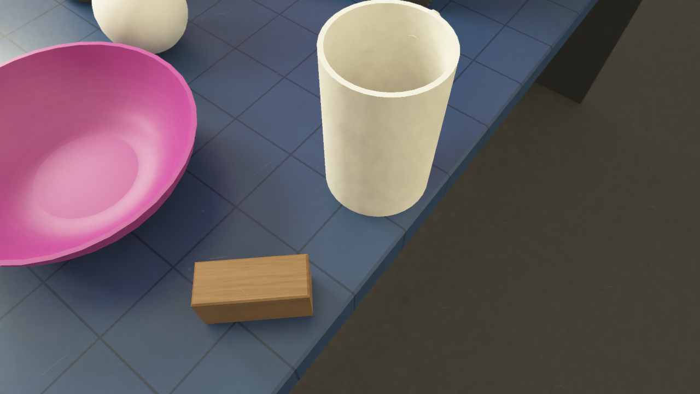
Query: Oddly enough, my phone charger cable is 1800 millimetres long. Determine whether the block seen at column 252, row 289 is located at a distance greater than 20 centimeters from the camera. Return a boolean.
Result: true
